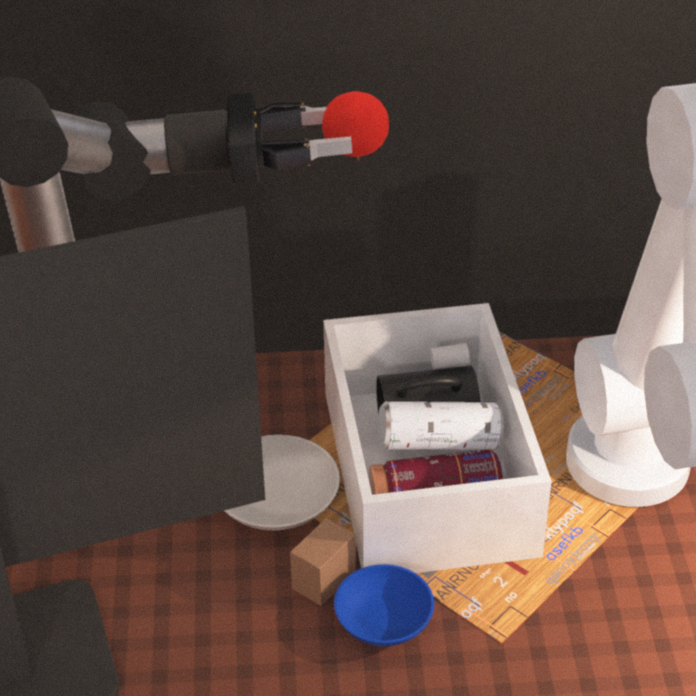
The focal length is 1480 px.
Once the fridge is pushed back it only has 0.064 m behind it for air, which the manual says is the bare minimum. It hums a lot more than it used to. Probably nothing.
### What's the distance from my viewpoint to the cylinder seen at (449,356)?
roughly 1.74 m

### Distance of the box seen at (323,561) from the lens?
roughly 1.55 m

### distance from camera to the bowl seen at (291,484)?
roughly 1.71 m

